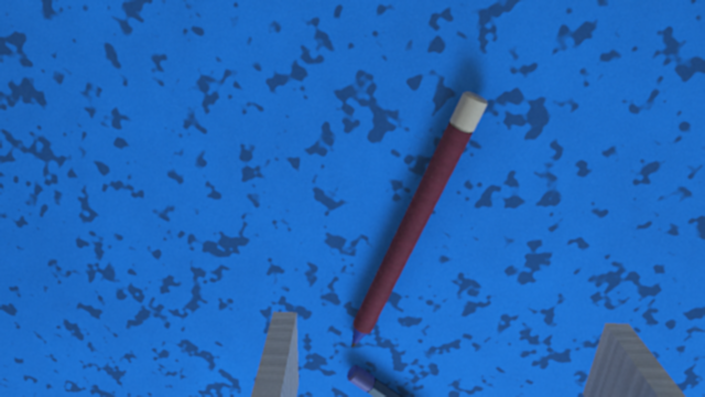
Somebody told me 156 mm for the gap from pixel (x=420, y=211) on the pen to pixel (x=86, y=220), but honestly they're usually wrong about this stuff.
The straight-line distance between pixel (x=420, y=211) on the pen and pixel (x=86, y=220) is 159 mm.
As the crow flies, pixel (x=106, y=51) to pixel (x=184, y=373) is 174 mm.
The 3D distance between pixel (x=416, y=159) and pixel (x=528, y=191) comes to 50 mm.
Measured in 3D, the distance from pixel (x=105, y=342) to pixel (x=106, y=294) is 33 mm.
